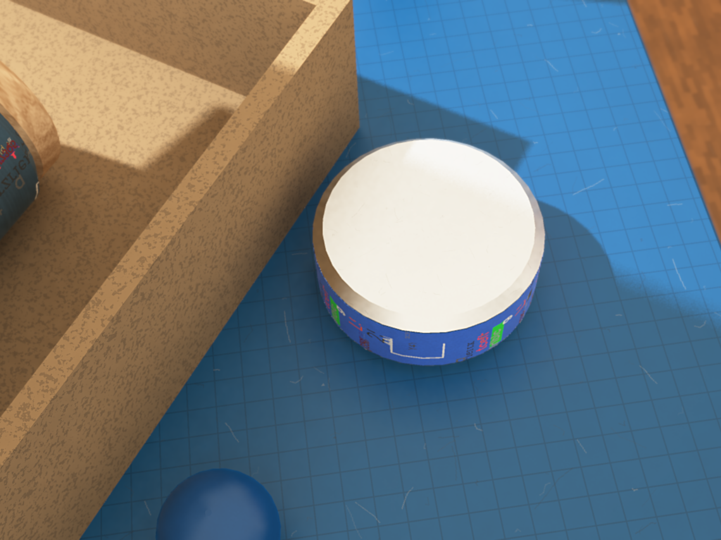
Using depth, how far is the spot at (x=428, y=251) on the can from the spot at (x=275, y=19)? 11 cm.
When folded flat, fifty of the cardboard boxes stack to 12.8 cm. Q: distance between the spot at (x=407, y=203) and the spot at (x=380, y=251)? 2.3 cm.
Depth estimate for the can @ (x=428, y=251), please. 35.1 cm.
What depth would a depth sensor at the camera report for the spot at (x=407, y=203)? 36.2 cm.
